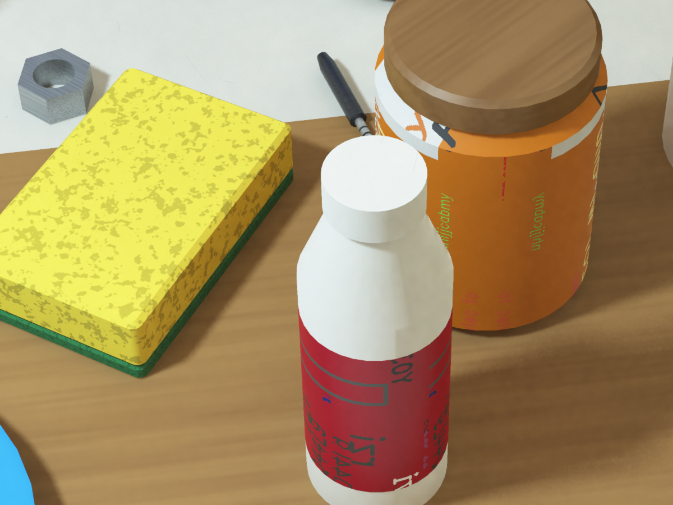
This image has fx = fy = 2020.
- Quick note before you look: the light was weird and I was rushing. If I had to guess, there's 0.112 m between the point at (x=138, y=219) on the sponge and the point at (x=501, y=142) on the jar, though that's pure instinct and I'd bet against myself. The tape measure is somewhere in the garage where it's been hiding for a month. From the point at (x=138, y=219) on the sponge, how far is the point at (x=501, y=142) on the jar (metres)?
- 0.143 m
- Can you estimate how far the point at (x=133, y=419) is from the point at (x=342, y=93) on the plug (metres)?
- 0.168 m
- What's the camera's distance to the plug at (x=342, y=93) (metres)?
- 0.78 m
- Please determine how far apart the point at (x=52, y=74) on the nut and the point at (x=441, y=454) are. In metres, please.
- 0.246 m
